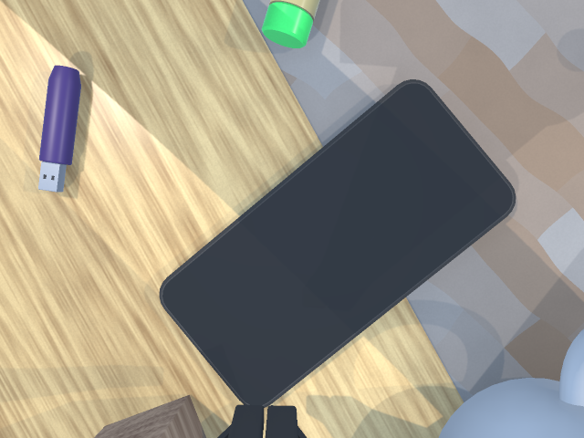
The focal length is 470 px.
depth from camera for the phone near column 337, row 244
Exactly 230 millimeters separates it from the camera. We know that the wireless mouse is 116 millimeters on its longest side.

230 millimeters.

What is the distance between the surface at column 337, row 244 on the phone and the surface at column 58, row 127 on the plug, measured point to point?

150 millimeters.

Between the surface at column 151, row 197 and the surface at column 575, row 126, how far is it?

218 millimeters.

